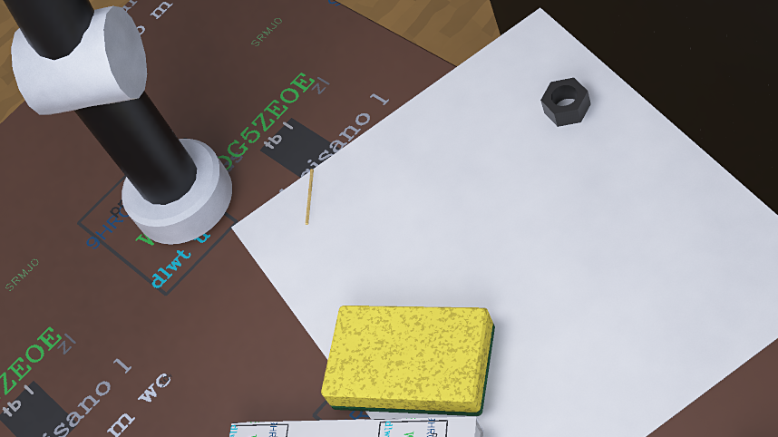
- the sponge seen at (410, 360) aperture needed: 3 inches
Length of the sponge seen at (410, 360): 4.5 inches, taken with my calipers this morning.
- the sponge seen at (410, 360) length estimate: 4.5 inches
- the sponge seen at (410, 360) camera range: 34.1 inches
